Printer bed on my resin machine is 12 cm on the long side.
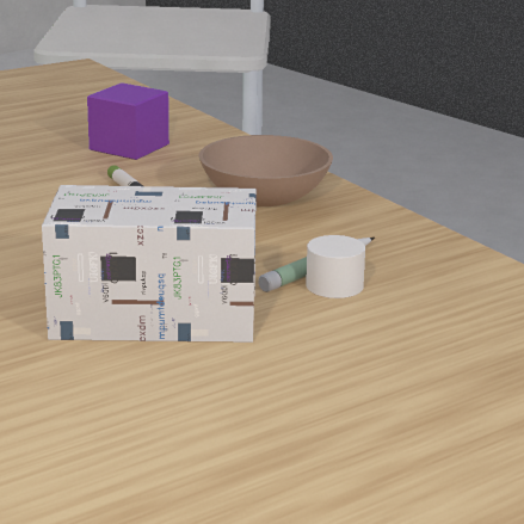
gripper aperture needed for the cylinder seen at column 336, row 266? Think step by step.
Depth ≈ 82.0 cm
Edge pixels: (307, 265), (364, 267)
Apparent size = √((364 - 307)² + (267 - 265)²) = 57 px
Focal length ≈ 1280 px
Actual size = depth · apparent size / focal length = 82.0 · 57 / 1280 = 3.7 cm
